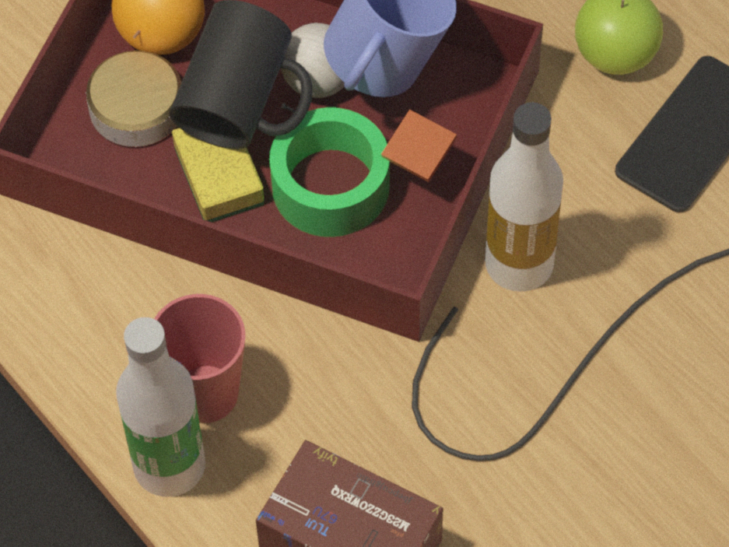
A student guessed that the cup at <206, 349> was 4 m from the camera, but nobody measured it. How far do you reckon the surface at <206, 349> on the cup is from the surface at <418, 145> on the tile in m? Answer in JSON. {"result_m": 0.26}
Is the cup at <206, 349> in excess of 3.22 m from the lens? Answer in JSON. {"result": false}
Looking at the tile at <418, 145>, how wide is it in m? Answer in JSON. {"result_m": 0.05}
